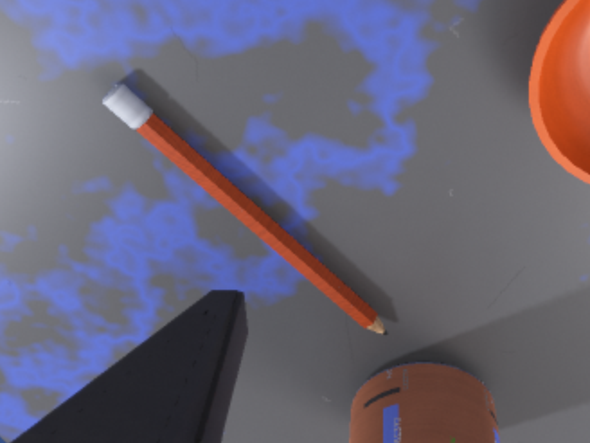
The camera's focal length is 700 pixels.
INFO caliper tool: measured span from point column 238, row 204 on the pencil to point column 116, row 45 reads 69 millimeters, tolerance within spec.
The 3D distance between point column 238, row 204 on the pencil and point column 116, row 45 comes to 69 millimeters.
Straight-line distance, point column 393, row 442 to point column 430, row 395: 25 millimeters.
